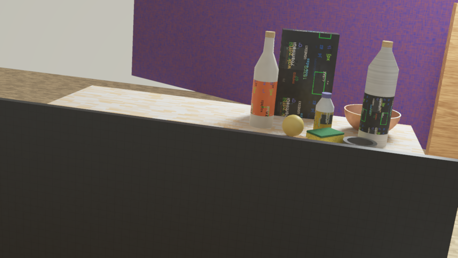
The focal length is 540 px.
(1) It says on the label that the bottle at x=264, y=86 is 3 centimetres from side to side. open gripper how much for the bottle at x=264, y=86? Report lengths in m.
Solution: 0.03 m
